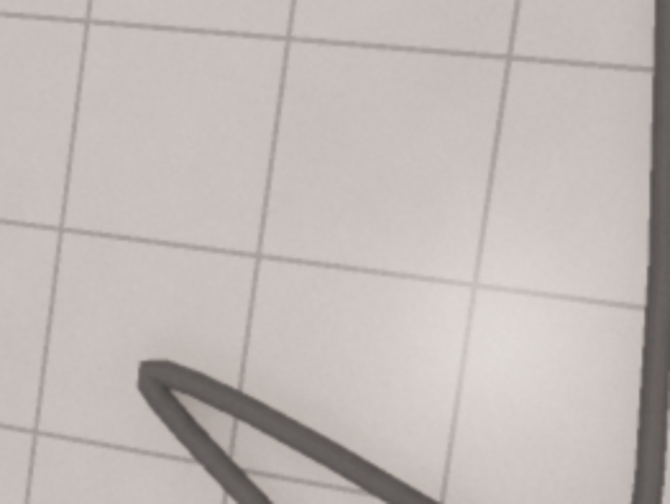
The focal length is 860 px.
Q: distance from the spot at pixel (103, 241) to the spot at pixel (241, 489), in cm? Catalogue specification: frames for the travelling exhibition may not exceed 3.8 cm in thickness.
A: I get 6.9 centimeters.
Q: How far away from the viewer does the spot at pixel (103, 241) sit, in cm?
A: The spot at pixel (103, 241) sits about 21 centimeters away.
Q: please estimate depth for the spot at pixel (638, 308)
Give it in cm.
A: I'd say 18.6 centimeters.
